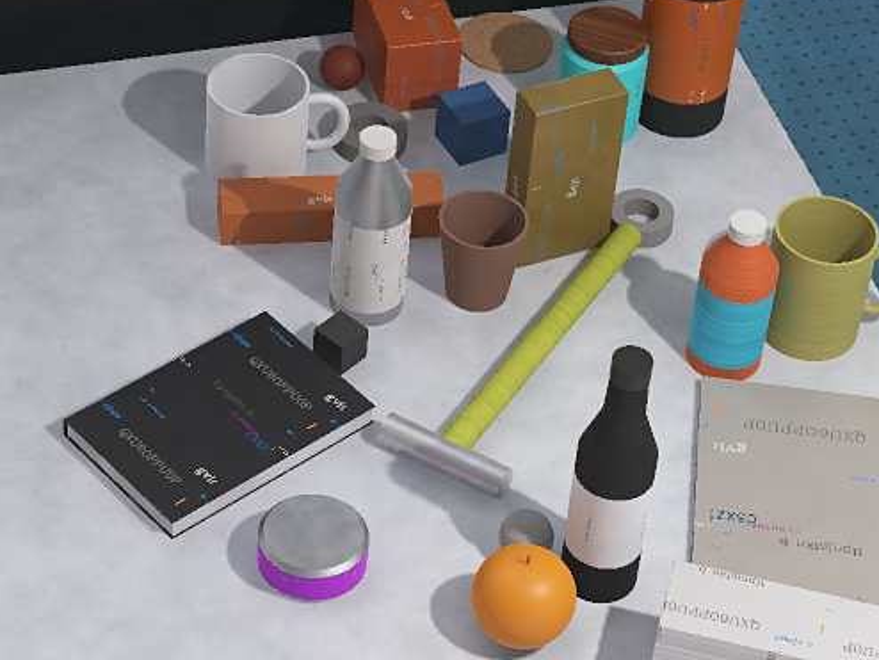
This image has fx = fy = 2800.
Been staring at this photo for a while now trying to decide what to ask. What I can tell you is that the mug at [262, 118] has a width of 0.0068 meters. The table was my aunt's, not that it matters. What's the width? Roughly 0.13 meters. The 0.0068 meters figure must have the wrong number or unit.
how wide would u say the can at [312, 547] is Around 0.08 meters, I'd say.
